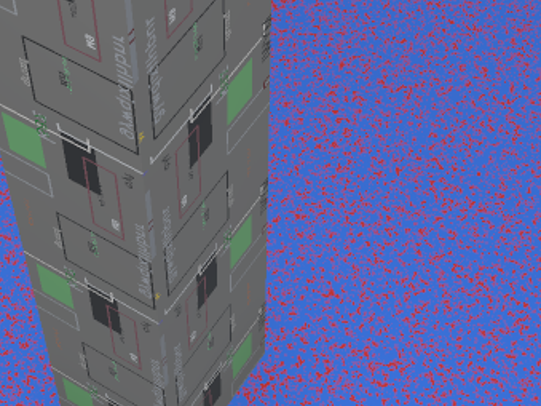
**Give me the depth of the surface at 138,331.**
about 30.7 centimeters

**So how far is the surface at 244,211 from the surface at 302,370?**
about 8.2 centimeters

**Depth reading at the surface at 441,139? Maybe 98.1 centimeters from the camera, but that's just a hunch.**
about 42.9 centimeters

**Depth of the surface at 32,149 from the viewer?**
about 27.1 centimeters

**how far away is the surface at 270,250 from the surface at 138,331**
about 10.4 centimeters

